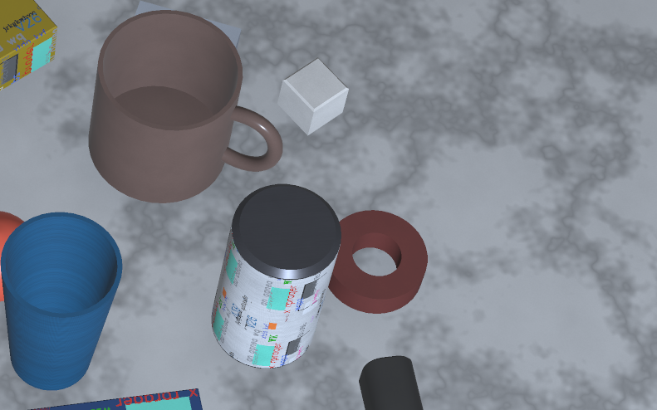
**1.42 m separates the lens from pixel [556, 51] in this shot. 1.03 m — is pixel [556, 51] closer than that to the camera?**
nope

